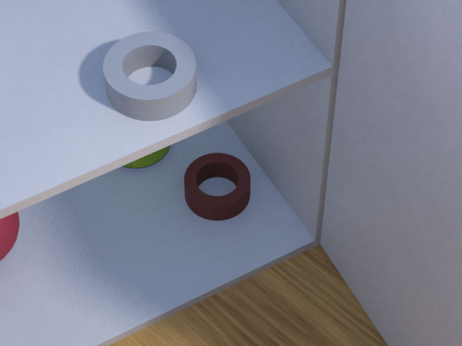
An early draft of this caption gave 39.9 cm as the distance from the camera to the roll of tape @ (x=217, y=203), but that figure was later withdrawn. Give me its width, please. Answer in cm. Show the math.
Depth ≈ 89.0 cm
Endpoints: (184, 186), (250, 186)
Size in the image = 250 - 184 = 66 px
Focal length ≈ 1200 px
Real size = depth × size in the image / focal length = 89.0 × 66 / 1200 = 4.9 cm
